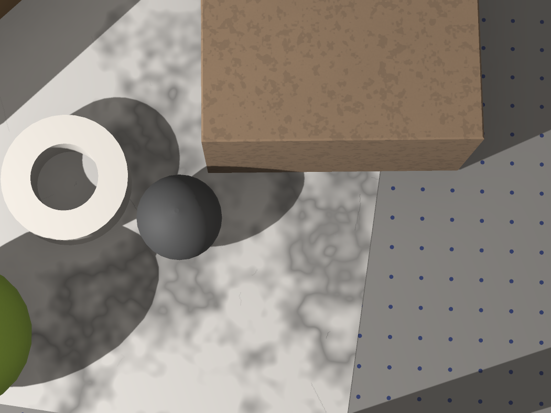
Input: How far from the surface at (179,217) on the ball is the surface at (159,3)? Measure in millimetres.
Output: 121 mm.
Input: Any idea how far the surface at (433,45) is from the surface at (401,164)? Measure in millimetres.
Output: 71 mm.
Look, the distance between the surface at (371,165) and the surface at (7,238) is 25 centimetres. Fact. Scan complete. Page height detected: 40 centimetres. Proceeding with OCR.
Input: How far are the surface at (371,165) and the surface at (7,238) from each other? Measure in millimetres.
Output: 250 mm.
